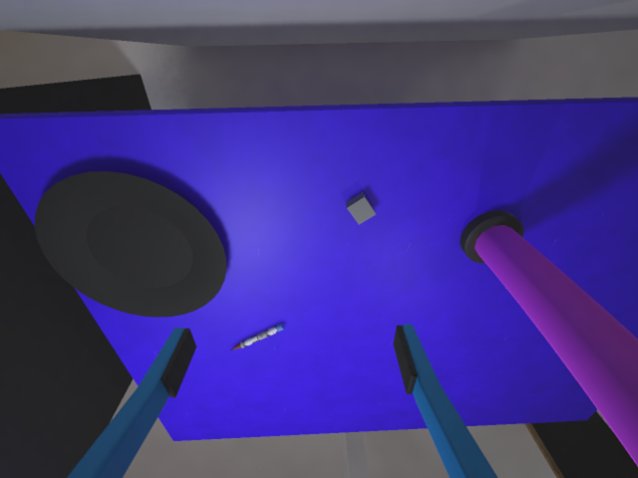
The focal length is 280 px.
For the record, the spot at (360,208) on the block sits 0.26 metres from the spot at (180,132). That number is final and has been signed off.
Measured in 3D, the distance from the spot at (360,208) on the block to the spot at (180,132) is 0.26 metres.
